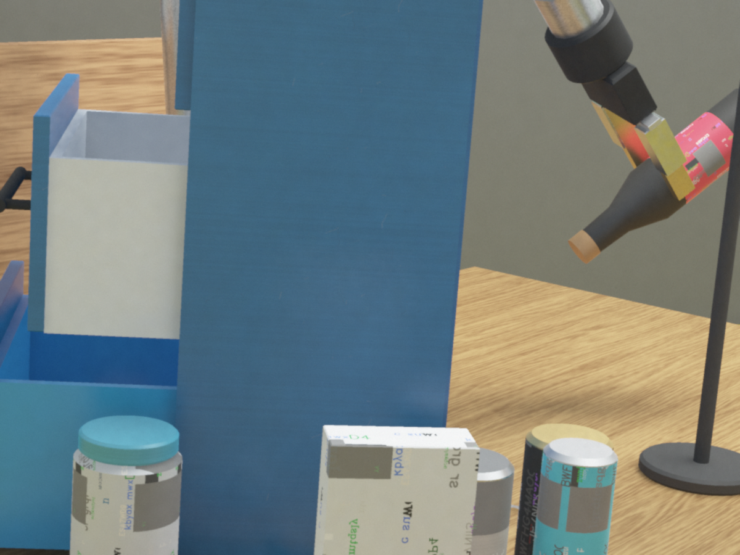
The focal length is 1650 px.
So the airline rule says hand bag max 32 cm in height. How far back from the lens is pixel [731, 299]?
486.1 cm

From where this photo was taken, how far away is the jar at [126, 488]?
114.2 cm

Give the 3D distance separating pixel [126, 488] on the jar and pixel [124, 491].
0.3 cm

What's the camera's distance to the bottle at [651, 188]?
163.7 cm

